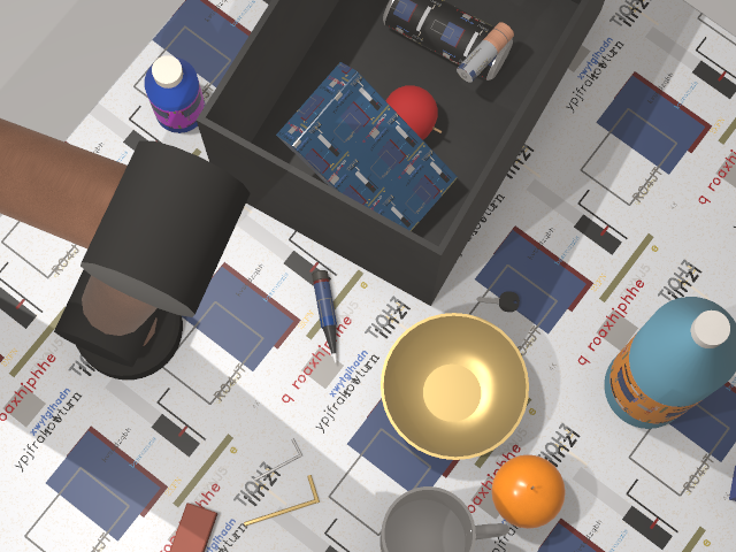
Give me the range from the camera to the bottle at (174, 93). About 1.583 m
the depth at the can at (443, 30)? About 1.646 m
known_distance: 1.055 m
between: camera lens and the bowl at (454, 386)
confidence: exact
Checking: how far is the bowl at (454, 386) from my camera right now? 1.055 m
